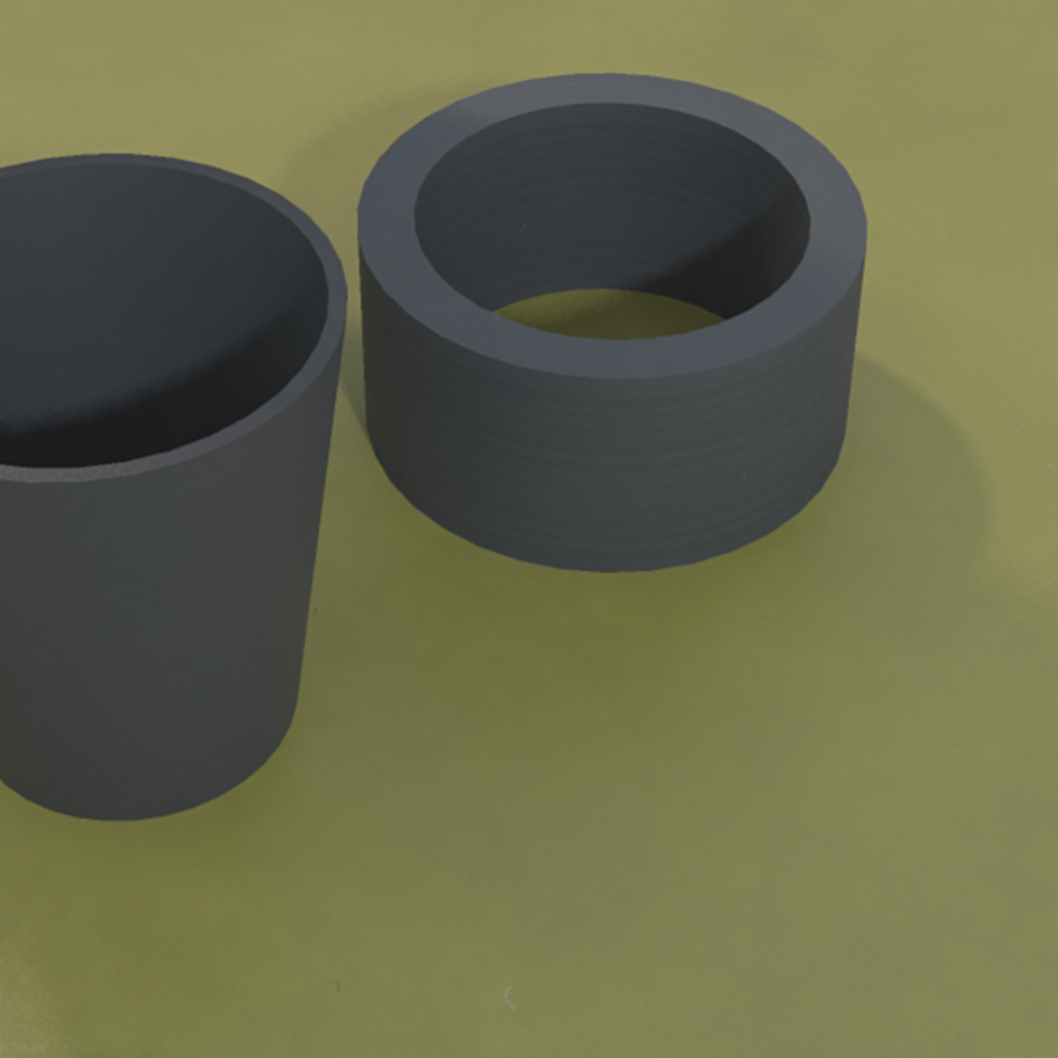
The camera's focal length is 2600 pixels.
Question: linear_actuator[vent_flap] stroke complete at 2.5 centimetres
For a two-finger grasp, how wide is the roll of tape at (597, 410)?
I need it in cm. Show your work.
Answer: Distance from the camera ≈ 49.2 cm
Edges: (363, 323), (857, 323)
Span in pixels = 857 − 363 = 494 px
Real span = distance from the camera × span in pixels ÷ focal length = 49.2 × 494 ÷ 2600 = 9.3 cm
